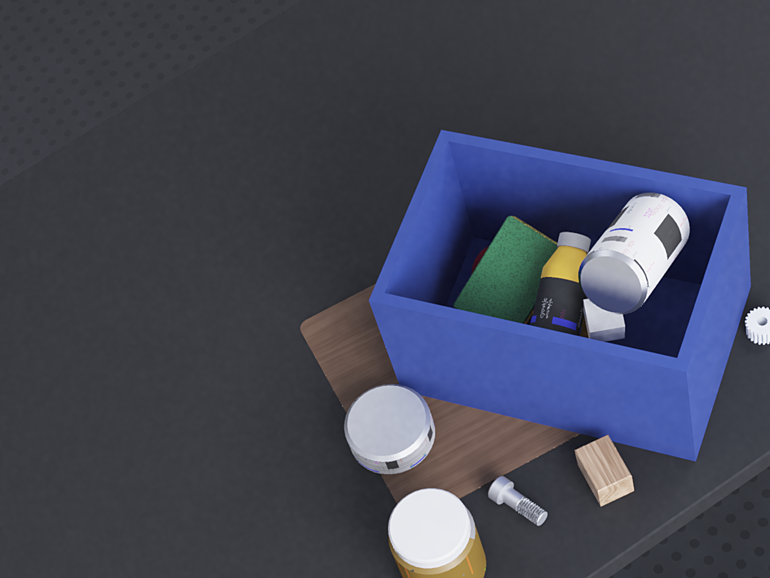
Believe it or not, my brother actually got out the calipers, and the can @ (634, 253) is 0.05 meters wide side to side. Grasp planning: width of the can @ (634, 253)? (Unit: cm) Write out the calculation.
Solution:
Real size ≈ 5.0 cm (your figure)
Answer: 5.0 cm
